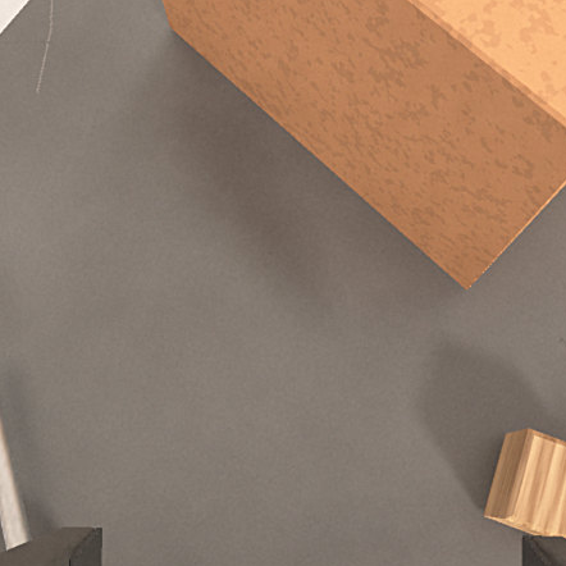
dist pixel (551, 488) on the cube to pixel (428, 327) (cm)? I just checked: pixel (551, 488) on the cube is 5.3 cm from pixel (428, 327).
5.3 cm.

